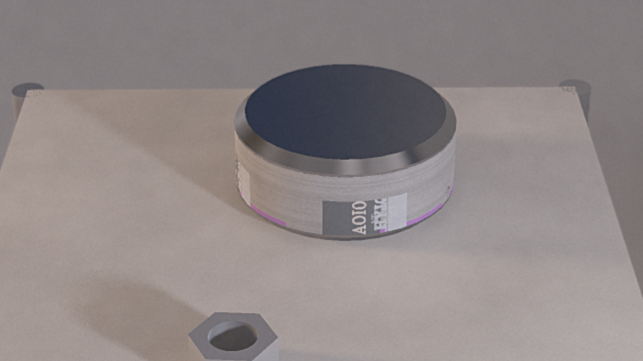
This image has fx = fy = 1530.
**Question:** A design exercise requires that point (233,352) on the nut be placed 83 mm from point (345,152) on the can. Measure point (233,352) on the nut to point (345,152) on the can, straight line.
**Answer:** 101 mm

